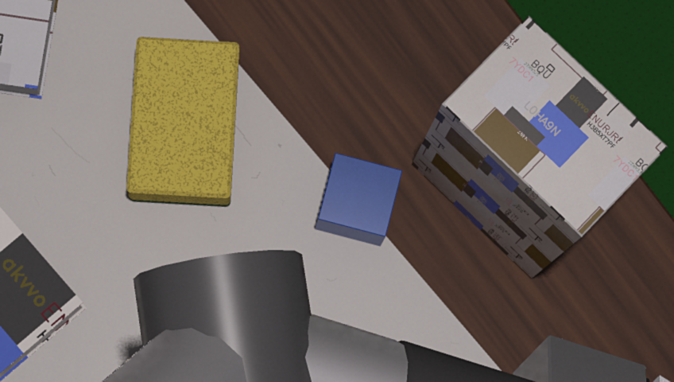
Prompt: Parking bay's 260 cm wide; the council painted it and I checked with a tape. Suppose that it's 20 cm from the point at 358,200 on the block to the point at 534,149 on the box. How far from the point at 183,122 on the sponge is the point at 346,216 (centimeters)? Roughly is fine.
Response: 14

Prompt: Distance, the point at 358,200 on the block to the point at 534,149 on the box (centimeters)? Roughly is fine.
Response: 20

